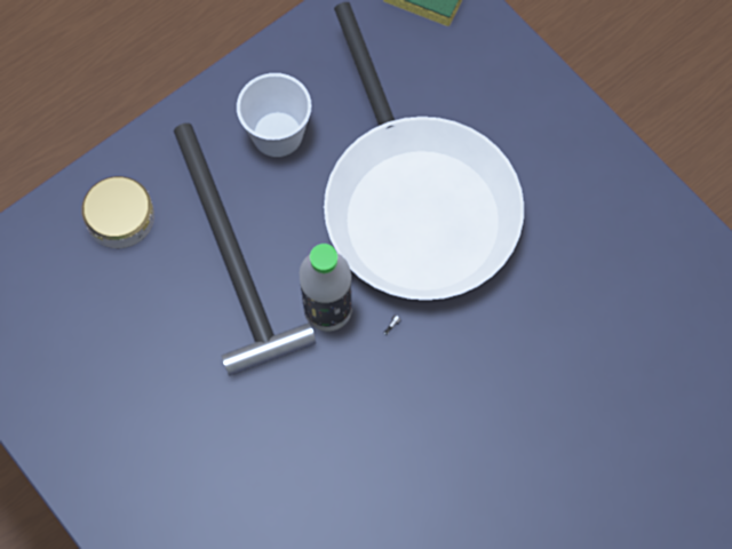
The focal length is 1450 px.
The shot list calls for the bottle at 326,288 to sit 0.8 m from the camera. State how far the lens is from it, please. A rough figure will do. 1.6 m.
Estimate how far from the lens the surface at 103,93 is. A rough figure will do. I'd estimate 2.5 m.
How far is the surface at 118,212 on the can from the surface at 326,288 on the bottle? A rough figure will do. ~0.3 m
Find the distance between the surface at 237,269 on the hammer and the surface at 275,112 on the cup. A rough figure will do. That's roughly 0.2 m.
